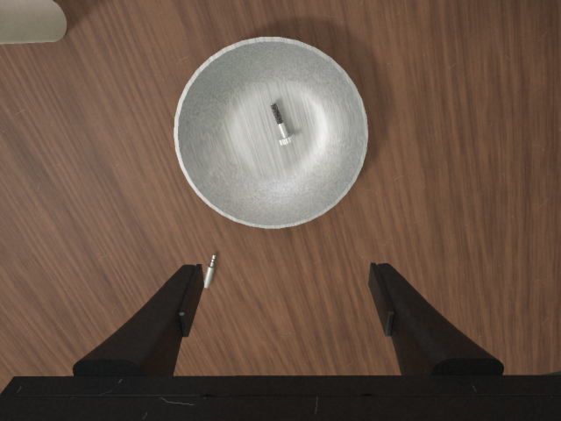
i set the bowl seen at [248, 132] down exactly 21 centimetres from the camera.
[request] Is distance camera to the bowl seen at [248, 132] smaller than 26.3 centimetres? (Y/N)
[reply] Y.
